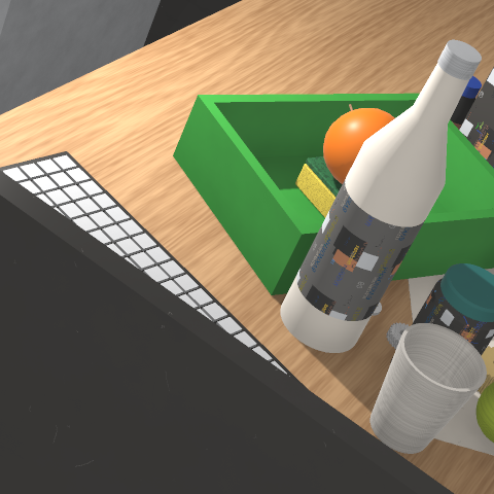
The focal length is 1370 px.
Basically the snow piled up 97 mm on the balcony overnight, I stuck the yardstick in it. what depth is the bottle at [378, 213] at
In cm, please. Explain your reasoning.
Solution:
True span ≈ 7.3 cm
Opposite edges: (348, 174), (427, 215)
Span in the image = sqrt((427 - 348)^2 + (215 - 174)^2) = 89 px
Distance = focal length * true span / span in the image = 1370 * 7.3 / 89 = 112.4 cm
